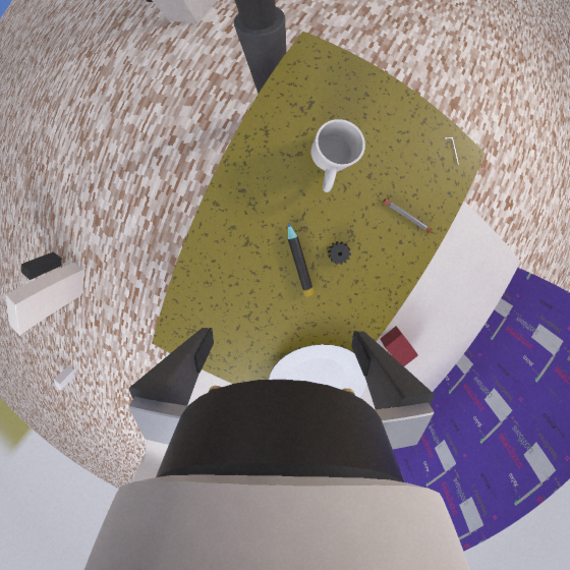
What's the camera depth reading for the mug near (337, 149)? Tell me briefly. 14 inches from the camera.
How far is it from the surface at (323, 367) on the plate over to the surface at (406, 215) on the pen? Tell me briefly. The distance is about 13.2 inches.
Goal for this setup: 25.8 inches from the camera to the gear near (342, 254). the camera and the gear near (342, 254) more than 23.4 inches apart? No.
